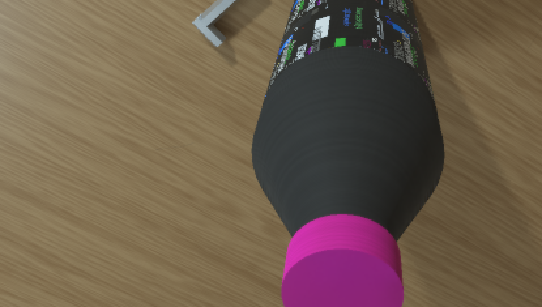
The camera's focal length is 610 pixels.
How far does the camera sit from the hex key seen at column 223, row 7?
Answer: 31.8 centimeters
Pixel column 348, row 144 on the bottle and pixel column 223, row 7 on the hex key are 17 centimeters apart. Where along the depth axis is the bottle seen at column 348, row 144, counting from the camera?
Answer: 16.5 centimeters
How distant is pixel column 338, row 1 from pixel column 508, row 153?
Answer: 16.6 centimeters
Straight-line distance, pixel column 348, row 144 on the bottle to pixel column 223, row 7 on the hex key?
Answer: 17 centimeters
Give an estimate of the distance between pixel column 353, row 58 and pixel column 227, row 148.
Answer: 18.7 centimeters
